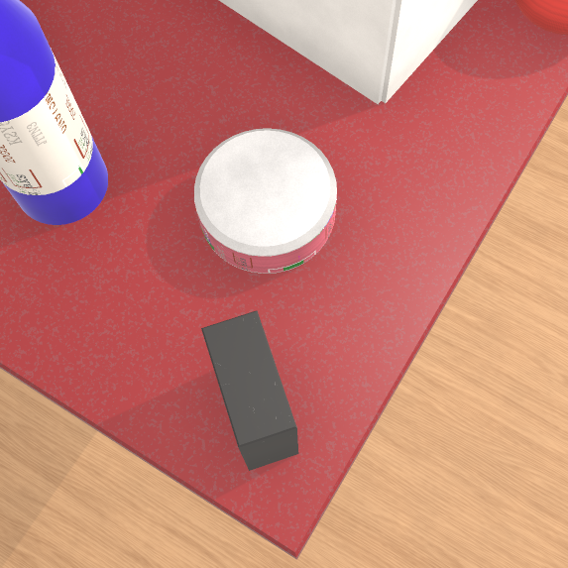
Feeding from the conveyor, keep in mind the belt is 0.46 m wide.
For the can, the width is 0.083 m.
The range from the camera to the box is 0.384 m.
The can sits 0.465 m from the camera.
